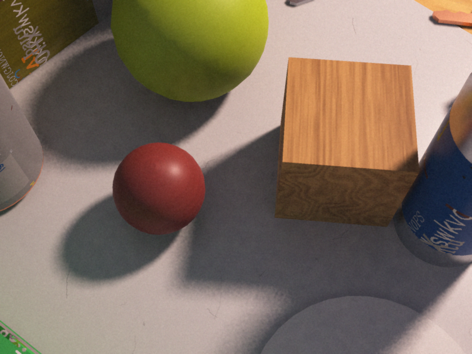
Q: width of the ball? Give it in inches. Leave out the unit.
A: 1.5
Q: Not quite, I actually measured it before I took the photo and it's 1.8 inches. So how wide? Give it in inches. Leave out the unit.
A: 1.8
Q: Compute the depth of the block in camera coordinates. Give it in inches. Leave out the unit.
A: 10.1
